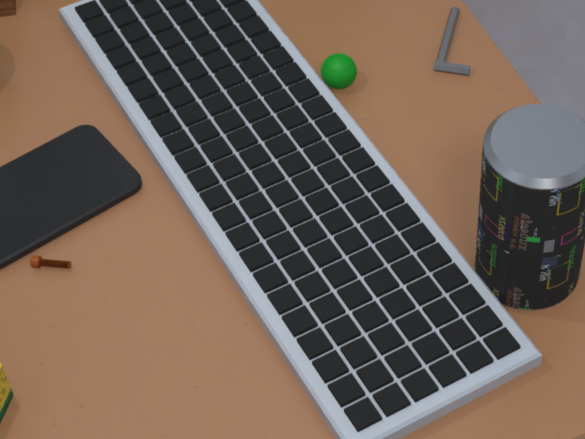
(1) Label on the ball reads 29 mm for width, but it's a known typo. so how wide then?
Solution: 24 mm.
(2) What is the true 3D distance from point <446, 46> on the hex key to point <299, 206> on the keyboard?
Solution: 188 mm.
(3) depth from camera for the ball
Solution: 954 mm.
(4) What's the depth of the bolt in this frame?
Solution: 861 mm.
